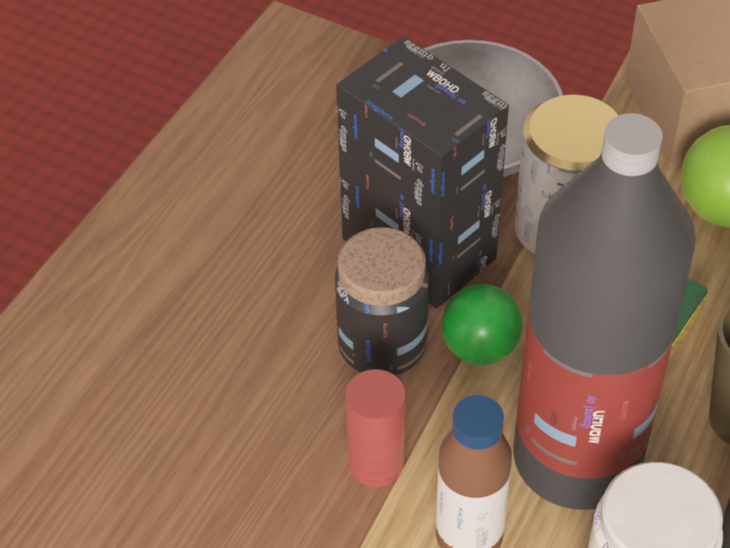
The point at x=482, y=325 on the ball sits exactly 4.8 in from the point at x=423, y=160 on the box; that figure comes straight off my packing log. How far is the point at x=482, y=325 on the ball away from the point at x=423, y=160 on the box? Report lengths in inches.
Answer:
4.8 in
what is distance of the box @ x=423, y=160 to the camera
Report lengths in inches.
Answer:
40.3 in
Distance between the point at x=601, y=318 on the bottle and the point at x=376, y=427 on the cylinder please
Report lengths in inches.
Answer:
7.5 in
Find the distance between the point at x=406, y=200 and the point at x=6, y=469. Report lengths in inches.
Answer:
13 in
